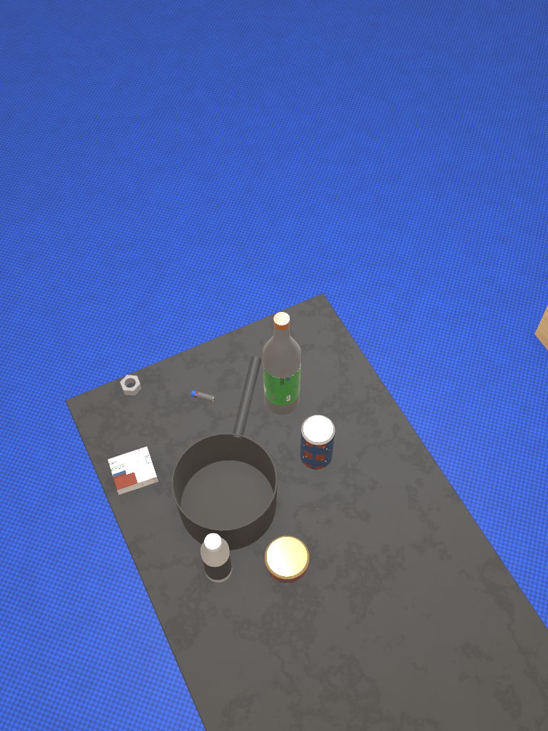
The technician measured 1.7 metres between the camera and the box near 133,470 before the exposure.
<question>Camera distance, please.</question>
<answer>1.7 metres.</answer>
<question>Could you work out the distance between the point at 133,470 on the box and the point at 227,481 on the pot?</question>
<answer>~0.2 metres.</answer>
